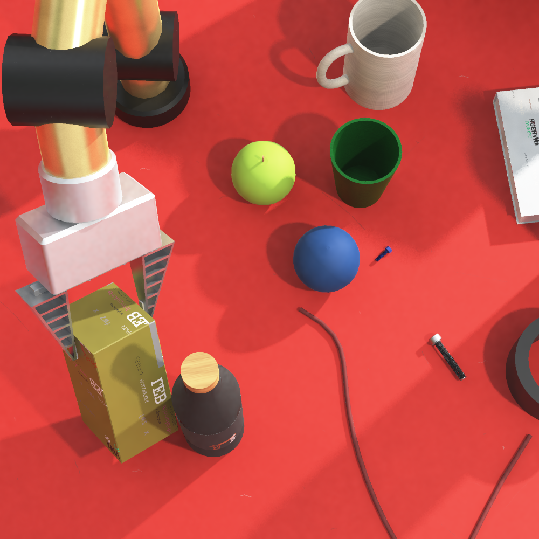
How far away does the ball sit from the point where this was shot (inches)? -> The depth is 44.3 in.
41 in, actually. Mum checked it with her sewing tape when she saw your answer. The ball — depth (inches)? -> Depth: 41 in.
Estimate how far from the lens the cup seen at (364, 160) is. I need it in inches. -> 44.2 in from the camera.
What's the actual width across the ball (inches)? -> 2.4 in wide.
